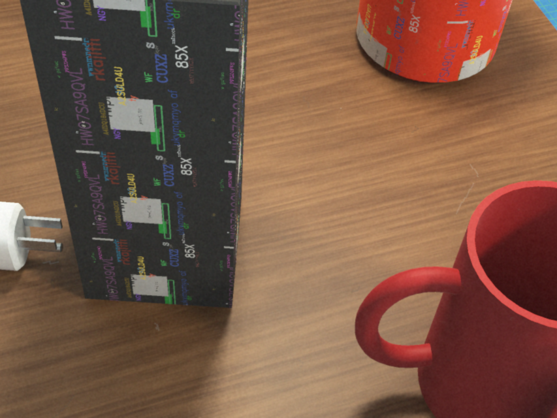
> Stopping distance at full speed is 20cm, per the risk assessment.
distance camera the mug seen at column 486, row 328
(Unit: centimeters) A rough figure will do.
34cm
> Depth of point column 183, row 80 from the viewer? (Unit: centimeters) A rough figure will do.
32cm
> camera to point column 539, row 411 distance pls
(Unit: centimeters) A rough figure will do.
37cm
